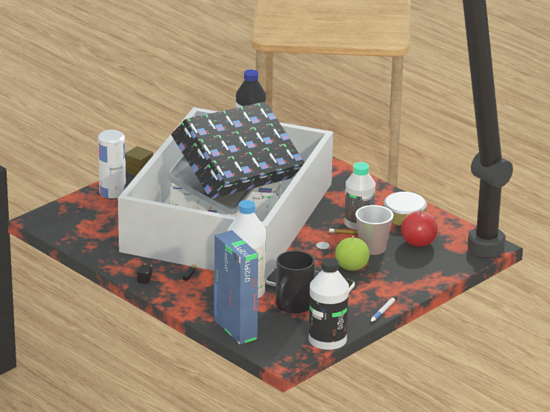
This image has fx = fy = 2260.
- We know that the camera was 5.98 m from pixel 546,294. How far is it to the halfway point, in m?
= 2.99
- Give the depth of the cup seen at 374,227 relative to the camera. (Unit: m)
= 4.31
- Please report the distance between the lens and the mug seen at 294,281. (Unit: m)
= 4.13
